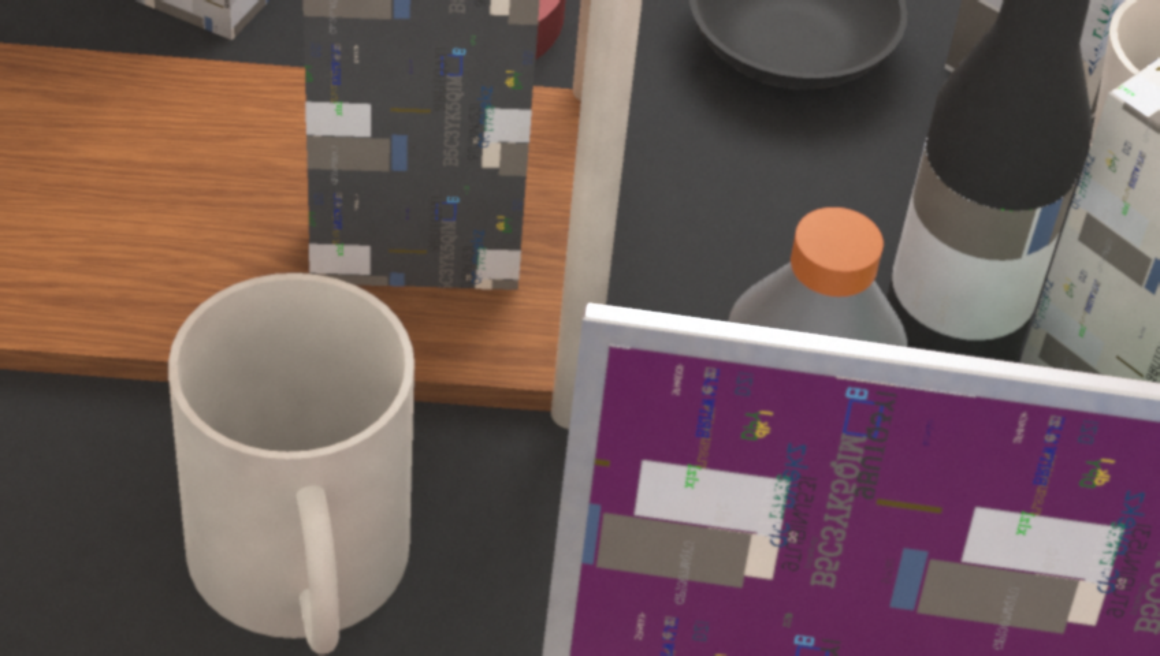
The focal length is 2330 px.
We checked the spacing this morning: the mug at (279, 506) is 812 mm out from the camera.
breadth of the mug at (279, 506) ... 83 mm
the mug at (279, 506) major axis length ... 137 mm
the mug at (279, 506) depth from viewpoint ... 812 mm
